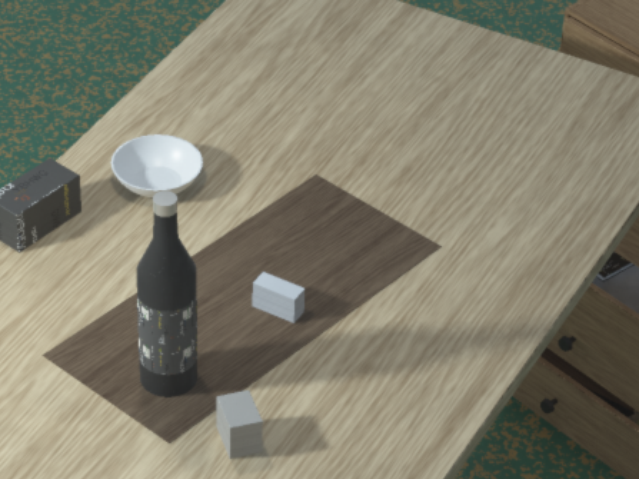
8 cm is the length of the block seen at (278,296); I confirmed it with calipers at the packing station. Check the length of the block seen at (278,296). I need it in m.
0.08 m
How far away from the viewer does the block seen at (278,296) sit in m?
approximately 3.11 m
